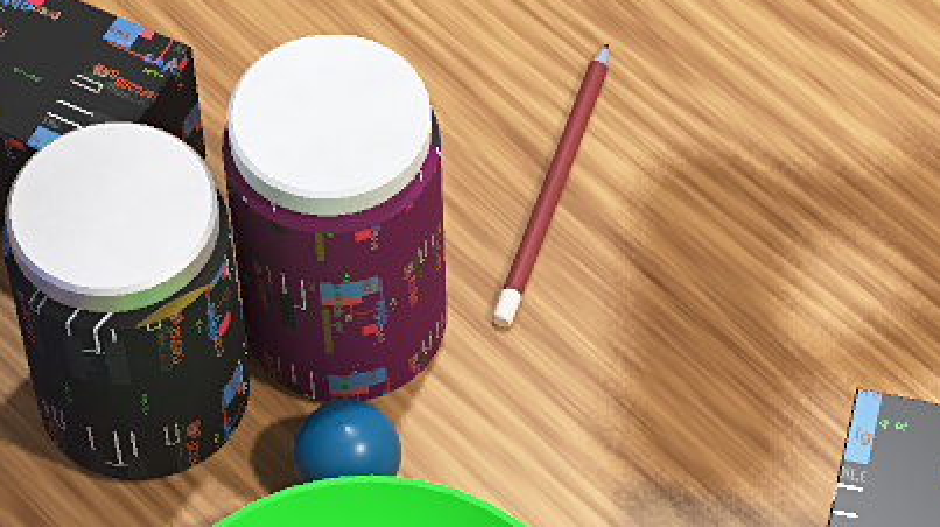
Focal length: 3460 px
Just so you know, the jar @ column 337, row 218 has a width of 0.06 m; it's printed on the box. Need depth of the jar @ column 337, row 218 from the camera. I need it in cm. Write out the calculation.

Real size ≈ 6.0 cm (as stated)
Endpoints: (232, 223), (442, 213)
Apparent size = √((442 - 232)² + (223 - 213)²) = 210 px
Distance = focal length · real size / apparent size = 3460 · 6.0 / 210 = 98.9 cm
